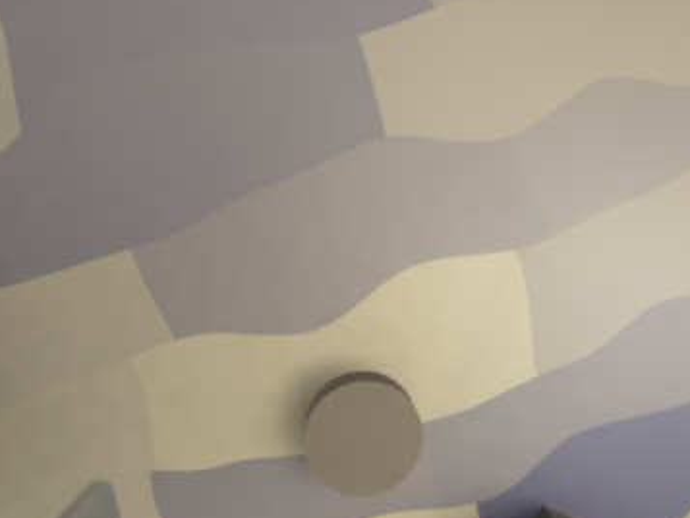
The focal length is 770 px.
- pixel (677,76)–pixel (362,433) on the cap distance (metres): 0.13
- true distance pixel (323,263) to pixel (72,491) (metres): 0.09
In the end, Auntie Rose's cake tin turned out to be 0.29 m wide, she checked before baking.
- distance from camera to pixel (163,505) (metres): 0.21
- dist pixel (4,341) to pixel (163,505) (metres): 0.06
